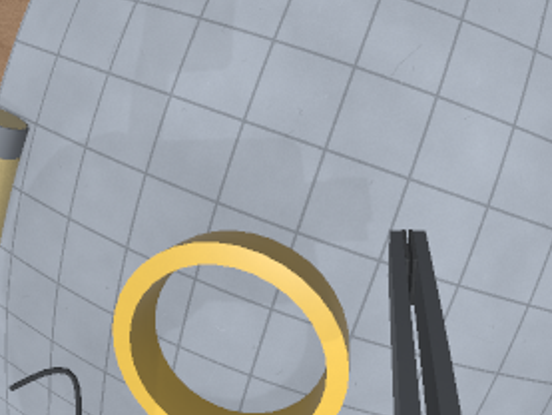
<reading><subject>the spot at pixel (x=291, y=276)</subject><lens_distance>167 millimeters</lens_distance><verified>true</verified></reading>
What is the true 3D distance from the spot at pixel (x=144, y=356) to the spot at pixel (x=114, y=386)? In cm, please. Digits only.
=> 5.2
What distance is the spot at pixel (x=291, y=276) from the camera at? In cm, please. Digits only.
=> 16.7
